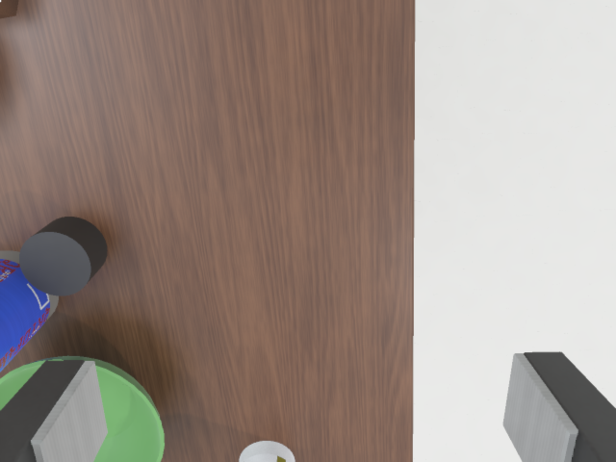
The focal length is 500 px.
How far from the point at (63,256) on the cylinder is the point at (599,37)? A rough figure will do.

About 1.25 metres.

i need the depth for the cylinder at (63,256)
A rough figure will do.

The cylinder at (63,256) sits about 0.34 metres away.

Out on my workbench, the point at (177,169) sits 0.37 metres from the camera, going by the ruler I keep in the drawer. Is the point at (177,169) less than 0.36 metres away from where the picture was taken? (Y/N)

N

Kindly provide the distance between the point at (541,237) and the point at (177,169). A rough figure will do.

Straight line: 1.25 metres.

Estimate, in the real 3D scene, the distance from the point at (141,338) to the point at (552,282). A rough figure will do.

1.31 metres

